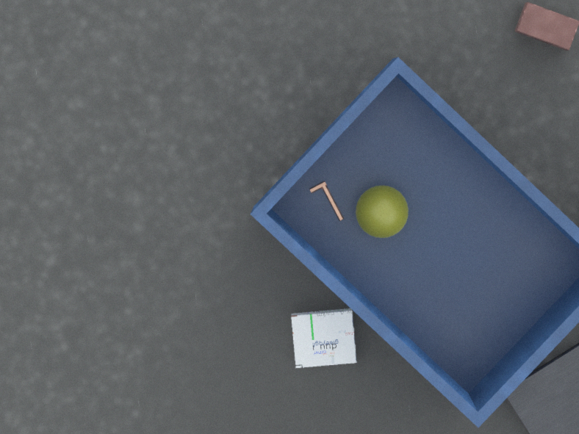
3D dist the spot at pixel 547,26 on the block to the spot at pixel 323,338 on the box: 1.6 feet
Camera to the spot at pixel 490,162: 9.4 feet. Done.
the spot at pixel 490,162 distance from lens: 9.4 feet
